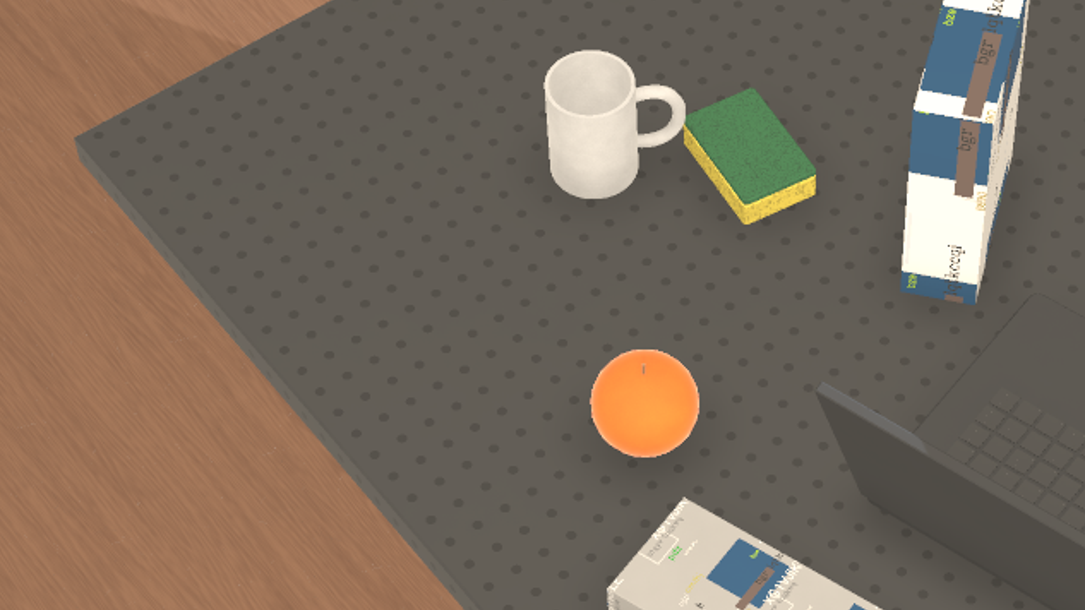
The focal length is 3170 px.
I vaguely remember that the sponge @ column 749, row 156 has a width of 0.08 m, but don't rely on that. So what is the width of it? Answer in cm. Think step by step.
Depth ≈ 234.5 cm
Edges: (714, 181), (786, 128)
Size in pixels = √((786 − 714)² + (181 − 128)²) = 89 px
Real size = depth × size in pixels / focal length = 234.5 × 89 / 3170 = 6.6 cm
